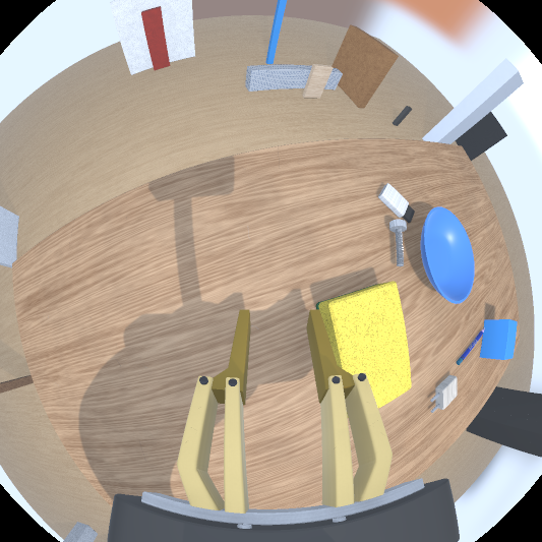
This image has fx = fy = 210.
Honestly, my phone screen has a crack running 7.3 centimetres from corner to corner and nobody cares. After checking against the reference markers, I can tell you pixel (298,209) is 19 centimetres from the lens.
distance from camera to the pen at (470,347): 19.8 centimetres.
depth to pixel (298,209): 19 centimetres.
